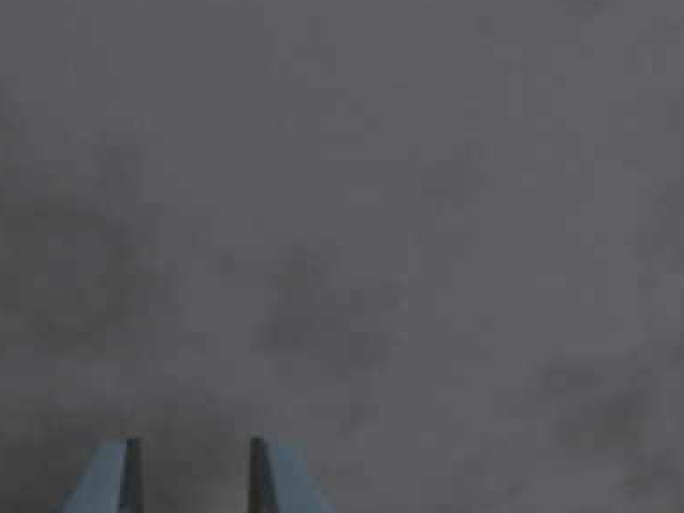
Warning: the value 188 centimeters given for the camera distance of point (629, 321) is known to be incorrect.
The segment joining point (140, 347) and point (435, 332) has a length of 5 centimeters.
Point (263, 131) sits 9 centimeters from the camera.
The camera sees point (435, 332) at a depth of 11 centimeters.
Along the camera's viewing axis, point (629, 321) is 12 centimeters out.
